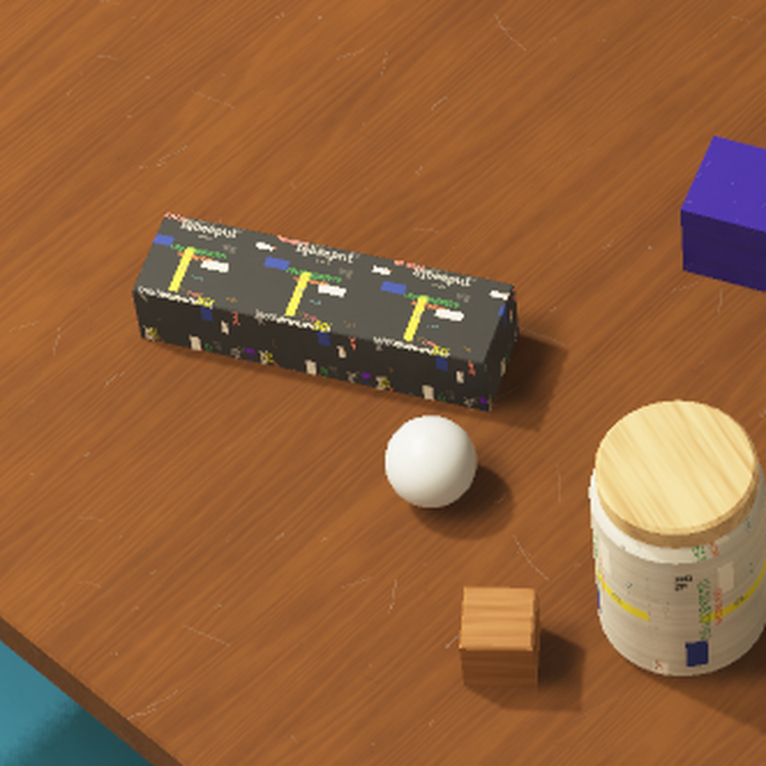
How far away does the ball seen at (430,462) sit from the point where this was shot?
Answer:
approx. 2.17 m
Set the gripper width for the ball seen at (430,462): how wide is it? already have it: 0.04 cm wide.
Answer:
It looks closer to 0.04 m, so I'd double-check that 0.04 cm.
